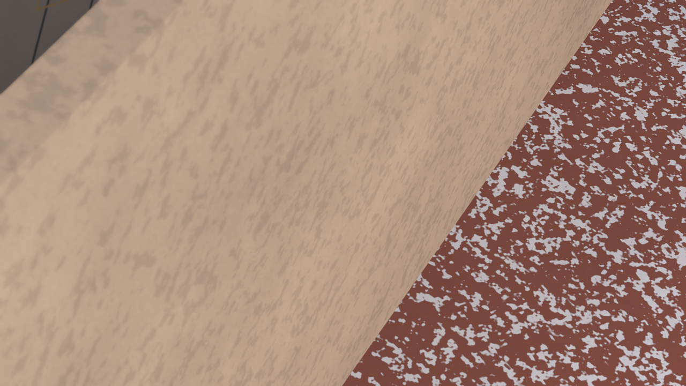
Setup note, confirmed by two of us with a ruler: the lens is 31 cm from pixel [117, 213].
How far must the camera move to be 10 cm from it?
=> 21 cm
